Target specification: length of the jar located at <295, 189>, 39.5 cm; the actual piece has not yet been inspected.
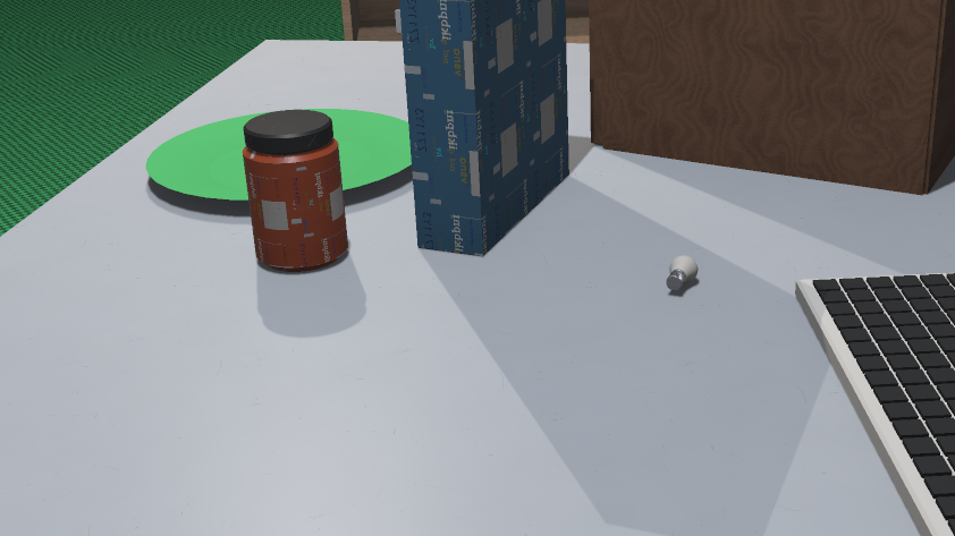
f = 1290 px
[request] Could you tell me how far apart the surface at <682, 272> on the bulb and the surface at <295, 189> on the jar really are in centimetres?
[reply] 28.8 cm
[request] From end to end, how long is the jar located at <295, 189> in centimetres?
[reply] 12.2 cm
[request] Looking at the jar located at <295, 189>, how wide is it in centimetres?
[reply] 6.8 cm
